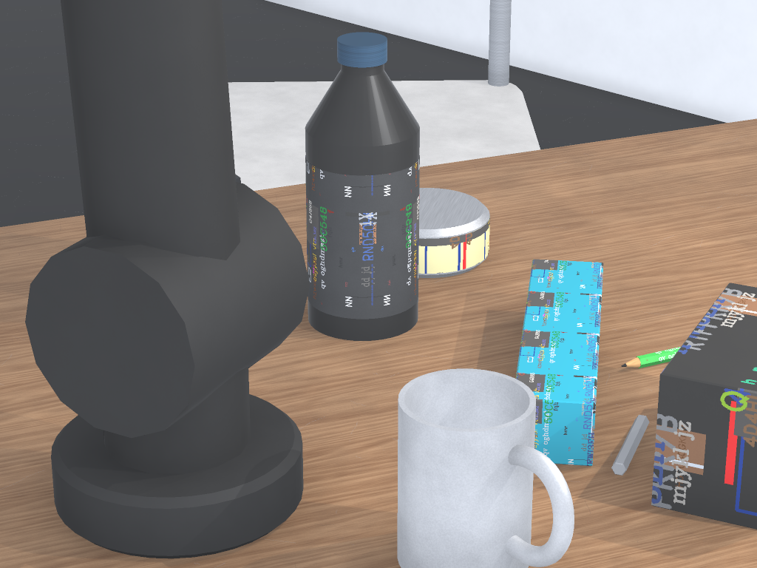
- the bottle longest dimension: 7.5 in
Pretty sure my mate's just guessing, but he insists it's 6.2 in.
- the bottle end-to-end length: 7.5 in
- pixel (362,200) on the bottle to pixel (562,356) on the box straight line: 6.3 in
